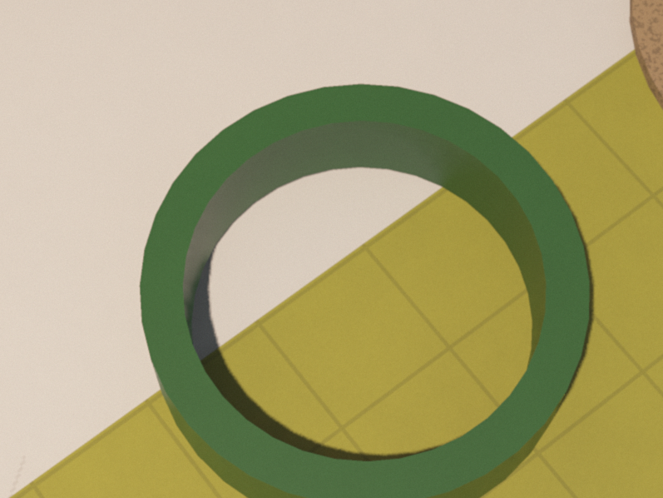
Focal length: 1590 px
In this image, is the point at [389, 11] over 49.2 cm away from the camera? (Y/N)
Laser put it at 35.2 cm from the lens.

N

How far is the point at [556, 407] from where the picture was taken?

The depth is 29.7 cm.

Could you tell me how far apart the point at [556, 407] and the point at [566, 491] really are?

It comes to 2.3 cm.

